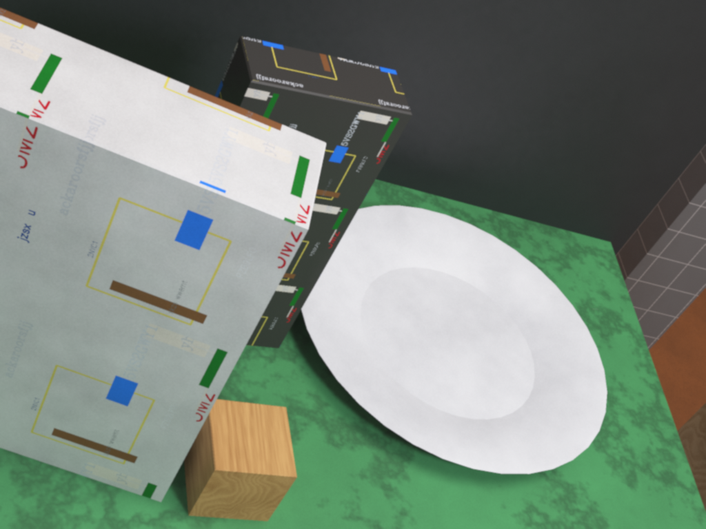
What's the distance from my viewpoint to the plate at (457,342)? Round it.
approximately 71 cm
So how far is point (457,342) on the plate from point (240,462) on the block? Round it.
approximately 22 cm
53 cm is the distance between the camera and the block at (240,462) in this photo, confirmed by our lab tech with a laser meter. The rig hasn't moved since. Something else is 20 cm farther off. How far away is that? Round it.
73 cm
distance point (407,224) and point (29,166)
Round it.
approximately 37 cm
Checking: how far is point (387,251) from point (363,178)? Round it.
approximately 18 cm
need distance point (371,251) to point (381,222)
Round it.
approximately 3 cm
